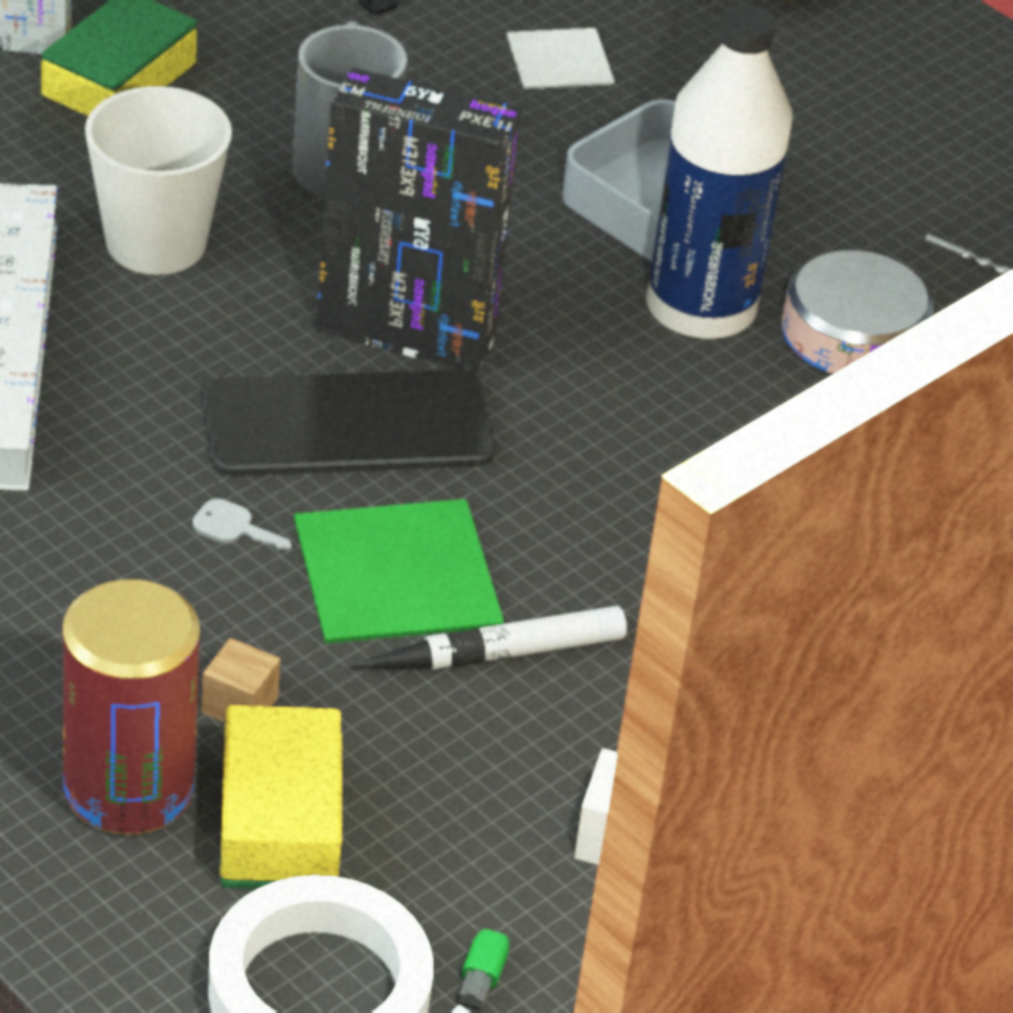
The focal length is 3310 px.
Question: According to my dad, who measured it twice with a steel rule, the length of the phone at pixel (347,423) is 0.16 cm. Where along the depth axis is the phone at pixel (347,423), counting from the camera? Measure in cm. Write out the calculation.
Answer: 0.16 cm can't be right, so I'll go by the picture.
Physical span: about 16.1 cm
Edges: (207, 427), (488, 416)
Span in pixels = sqrt((488 - 207)^2 + (427 - 416)^2) = 281 px
Distance = focal length * physical span / span in pixels = 3310 * 16.1 / 281 = 189.6 cm
